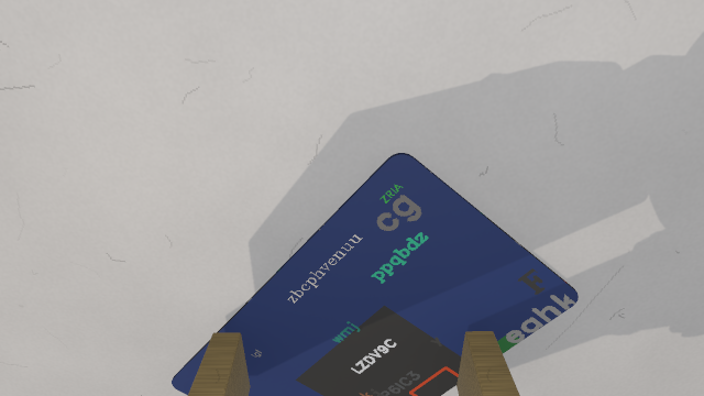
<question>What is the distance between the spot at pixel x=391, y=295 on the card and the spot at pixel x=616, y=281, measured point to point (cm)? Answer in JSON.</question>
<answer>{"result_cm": 4.8}</answer>
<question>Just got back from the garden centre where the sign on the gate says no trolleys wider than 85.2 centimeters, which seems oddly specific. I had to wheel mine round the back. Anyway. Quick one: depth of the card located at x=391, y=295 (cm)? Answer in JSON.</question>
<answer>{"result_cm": 10.3}</answer>
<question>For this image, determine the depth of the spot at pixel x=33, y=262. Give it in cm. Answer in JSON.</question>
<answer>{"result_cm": 10.2}</answer>
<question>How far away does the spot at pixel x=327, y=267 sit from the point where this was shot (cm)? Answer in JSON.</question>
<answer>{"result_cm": 10}</answer>
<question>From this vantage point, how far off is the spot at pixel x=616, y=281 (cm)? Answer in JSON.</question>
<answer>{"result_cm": 10.1}</answer>
